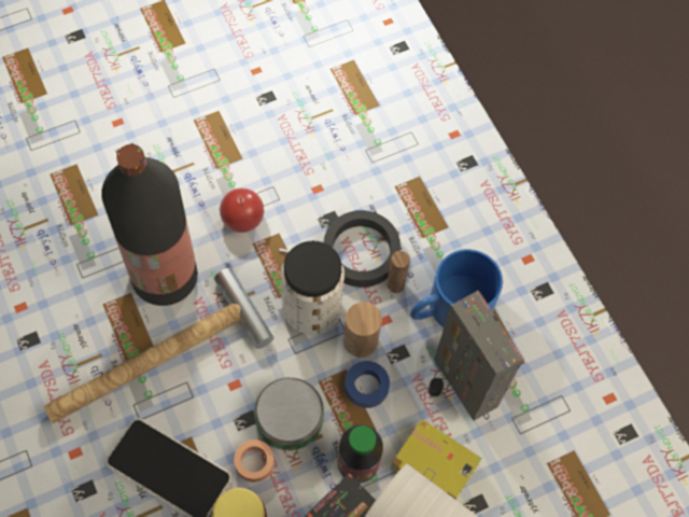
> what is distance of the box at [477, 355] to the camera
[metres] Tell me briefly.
The distance between the lens and the box at [477, 355] is 1.24m.
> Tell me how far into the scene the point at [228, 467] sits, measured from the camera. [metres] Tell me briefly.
The z-distance from the camera to the point at [228, 467] is 1.34m.
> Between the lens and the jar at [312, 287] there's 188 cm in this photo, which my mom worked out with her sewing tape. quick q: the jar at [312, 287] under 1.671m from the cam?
nope
